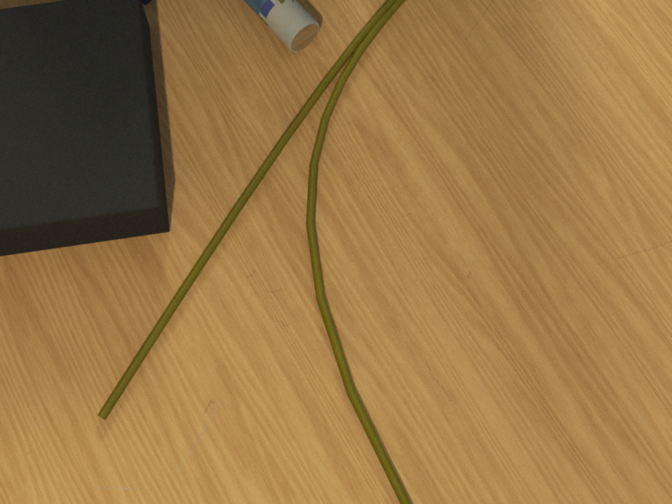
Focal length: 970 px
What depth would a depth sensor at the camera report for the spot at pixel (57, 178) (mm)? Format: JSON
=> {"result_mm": 476}
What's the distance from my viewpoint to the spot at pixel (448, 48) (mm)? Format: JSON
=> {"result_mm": 540}
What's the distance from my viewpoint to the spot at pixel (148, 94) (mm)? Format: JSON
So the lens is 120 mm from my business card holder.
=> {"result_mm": 497}
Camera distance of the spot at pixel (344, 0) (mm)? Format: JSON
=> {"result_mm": 551}
